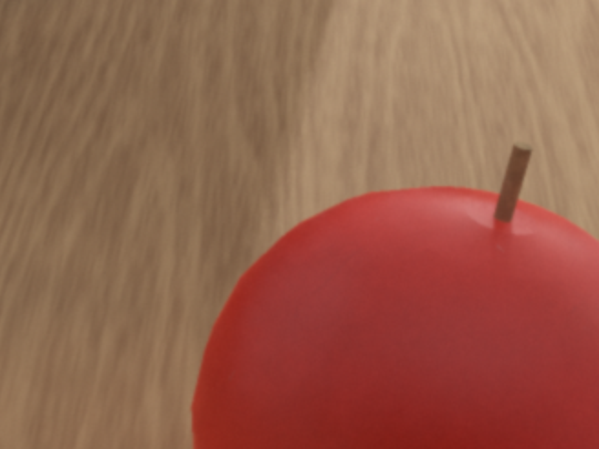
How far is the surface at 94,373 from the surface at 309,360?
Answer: 0.094 m
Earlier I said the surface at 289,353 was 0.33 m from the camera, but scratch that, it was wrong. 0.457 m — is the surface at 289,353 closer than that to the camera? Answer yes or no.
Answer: yes
